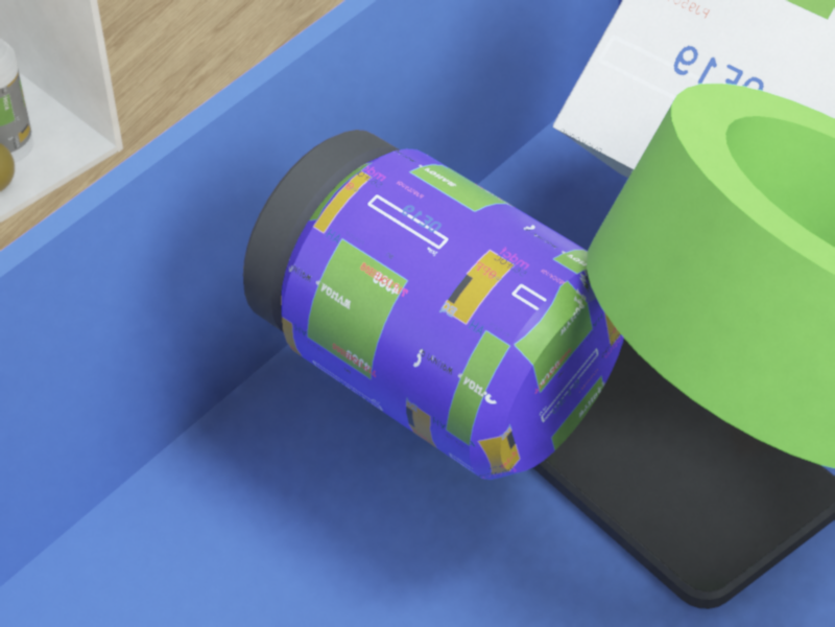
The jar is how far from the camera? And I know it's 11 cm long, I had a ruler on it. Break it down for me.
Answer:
True span ≈ 11.0 cm (as stated)
Opposite edges: (274, 191), (592, 403)
Span in pixels = √((592 - 274)² + (403 - 191)²) = 382 px
Focal length ≈ 1980 px
Depth = focal length · true span / span in pixels = 1980 · 11.0 / 382 = 57.0 cm
